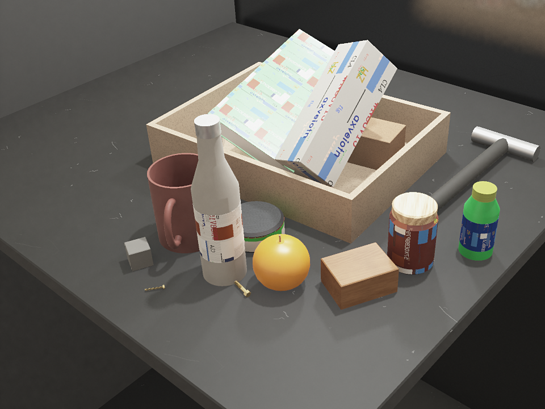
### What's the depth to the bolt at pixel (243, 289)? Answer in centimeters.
88.3 cm

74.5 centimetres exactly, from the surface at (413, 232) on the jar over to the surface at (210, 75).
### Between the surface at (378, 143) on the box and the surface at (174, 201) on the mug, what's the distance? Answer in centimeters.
35.8 cm

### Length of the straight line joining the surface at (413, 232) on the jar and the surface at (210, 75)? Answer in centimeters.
74.5 cm

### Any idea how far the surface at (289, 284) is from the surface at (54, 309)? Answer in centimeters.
95.1 cm

